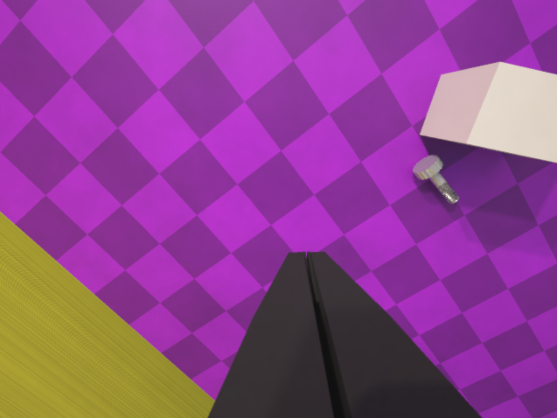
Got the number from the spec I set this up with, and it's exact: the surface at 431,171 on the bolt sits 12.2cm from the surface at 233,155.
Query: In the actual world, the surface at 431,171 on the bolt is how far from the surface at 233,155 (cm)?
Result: It comes to 12.2cm.
